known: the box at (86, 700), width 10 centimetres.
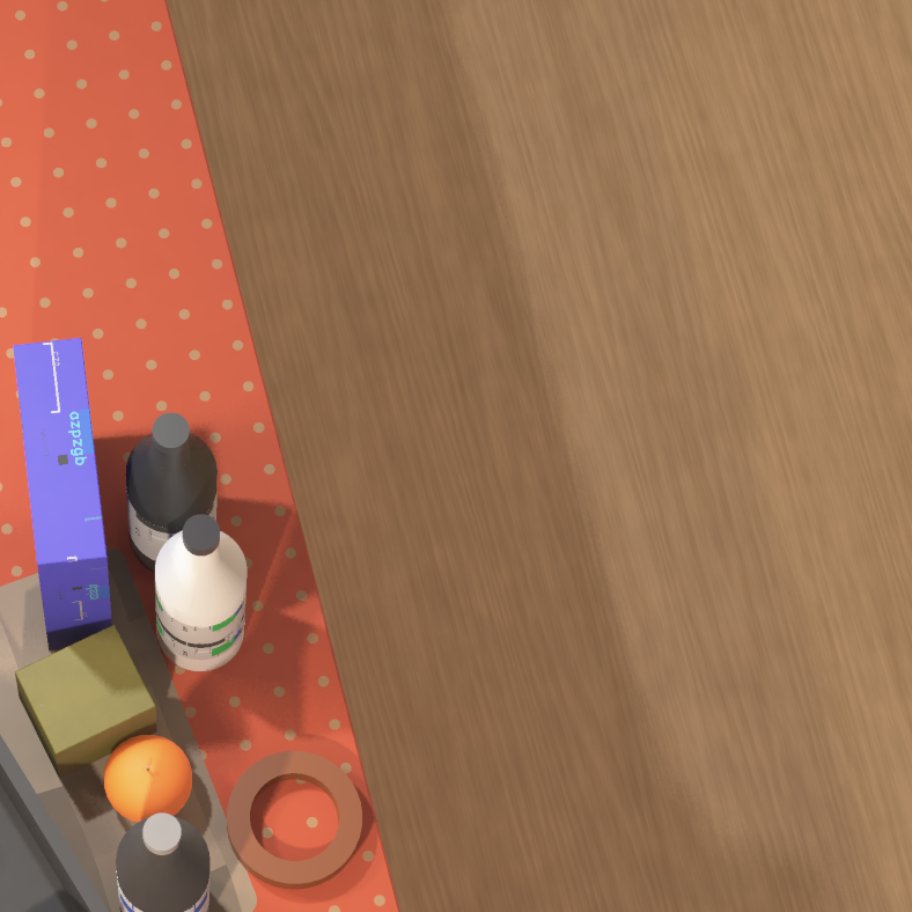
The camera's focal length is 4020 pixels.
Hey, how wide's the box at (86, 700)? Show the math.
Physical size = 10.0 cm (from the question)
No estimate is needed, so the answer is 10.0 cm.
